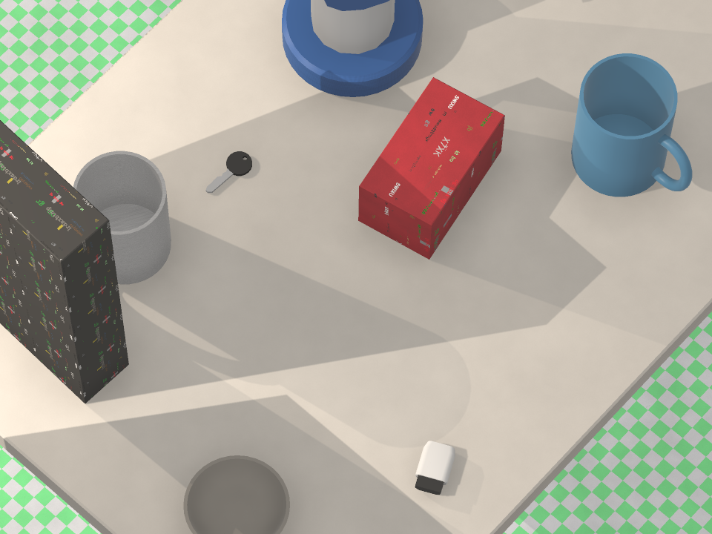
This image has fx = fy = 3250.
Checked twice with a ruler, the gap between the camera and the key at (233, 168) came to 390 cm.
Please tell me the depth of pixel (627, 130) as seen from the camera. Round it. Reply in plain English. The depth is 393 cm.
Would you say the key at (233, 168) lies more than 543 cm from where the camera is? No
